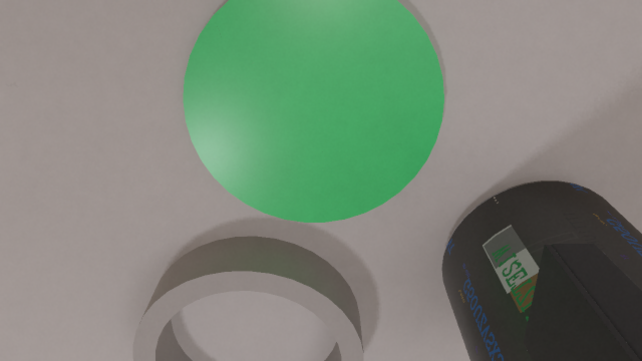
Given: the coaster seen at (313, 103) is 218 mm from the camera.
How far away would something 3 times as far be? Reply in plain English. Going by the figure you gave, it's 654 mm.
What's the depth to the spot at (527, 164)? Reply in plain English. It's 236 mm away.
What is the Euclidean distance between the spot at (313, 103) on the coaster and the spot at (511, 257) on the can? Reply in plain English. It comes to 102 mm.
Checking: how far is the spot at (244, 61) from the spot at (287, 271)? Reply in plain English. It comes to 95 mm.
